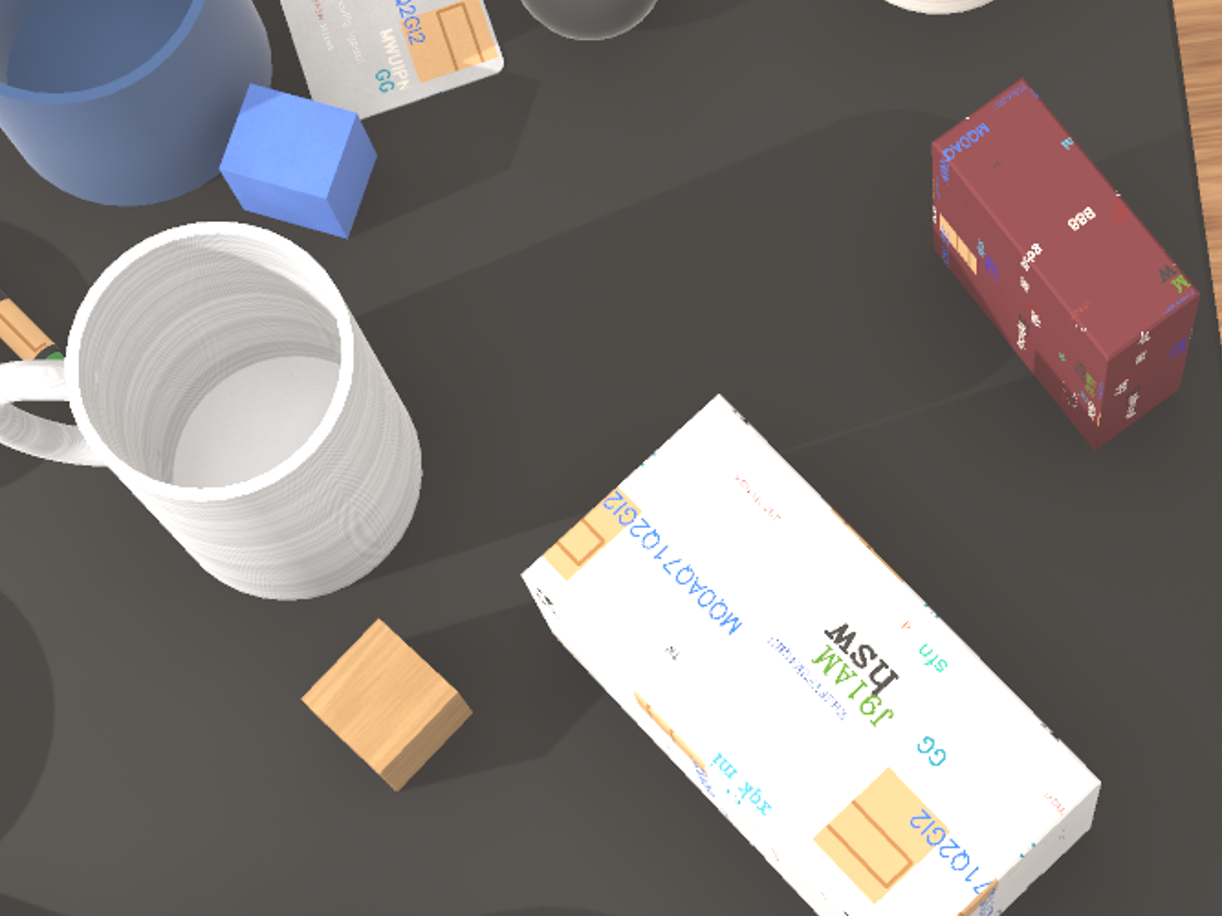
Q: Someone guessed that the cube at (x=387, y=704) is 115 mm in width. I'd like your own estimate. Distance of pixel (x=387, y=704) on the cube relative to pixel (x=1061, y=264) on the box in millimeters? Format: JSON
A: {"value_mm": 207}
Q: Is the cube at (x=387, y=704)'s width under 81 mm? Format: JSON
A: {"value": true}
